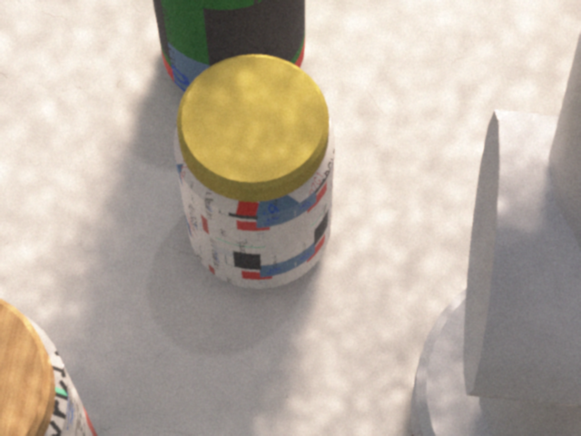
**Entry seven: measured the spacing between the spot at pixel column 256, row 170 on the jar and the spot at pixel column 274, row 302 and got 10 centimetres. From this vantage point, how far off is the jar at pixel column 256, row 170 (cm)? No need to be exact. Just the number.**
51

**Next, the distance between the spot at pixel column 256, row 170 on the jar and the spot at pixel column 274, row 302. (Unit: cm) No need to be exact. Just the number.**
10

